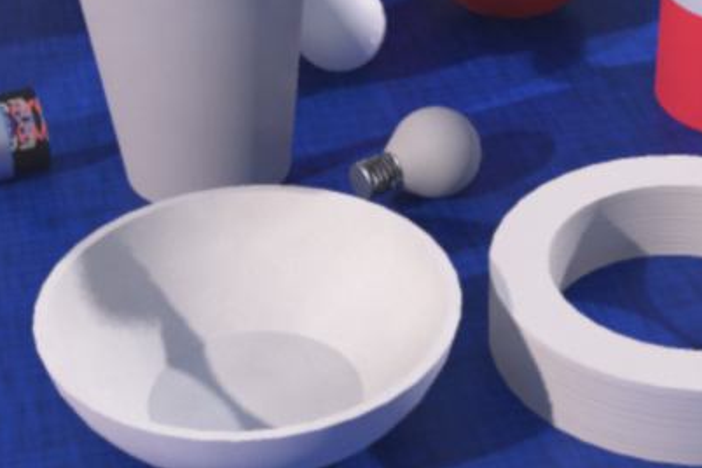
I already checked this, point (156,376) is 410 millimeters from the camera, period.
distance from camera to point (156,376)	410 millimeters
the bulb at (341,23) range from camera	509 millimeters
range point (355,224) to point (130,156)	78 millimeters
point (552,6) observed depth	536 millimeters
